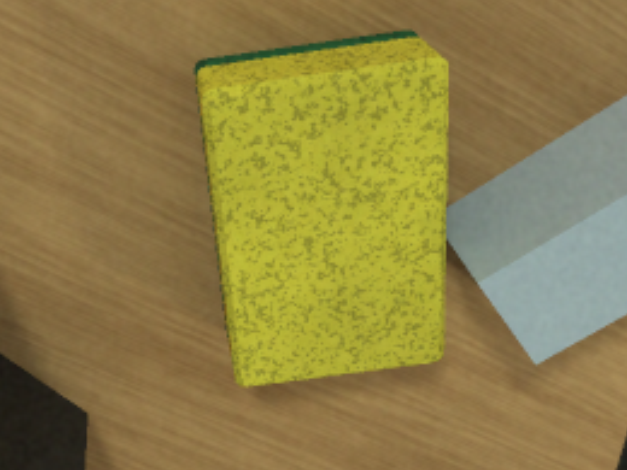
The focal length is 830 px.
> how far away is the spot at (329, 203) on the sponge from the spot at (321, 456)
0.128 meters
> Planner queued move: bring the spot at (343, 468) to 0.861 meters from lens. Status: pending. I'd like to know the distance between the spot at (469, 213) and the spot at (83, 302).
0.129 meters
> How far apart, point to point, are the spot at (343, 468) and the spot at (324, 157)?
0.15 meters
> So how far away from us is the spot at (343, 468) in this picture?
0.335 meters
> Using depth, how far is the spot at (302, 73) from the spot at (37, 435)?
0.146 meters
